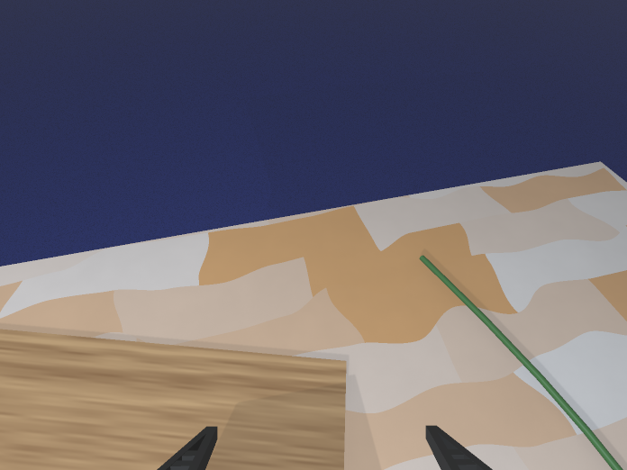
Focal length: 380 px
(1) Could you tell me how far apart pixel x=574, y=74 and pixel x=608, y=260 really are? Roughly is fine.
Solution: 2.57 meters.
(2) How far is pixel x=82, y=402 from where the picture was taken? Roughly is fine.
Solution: 0.27 meters.
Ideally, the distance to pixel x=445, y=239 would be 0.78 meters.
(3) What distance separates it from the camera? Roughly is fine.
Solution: 0.38 meters.
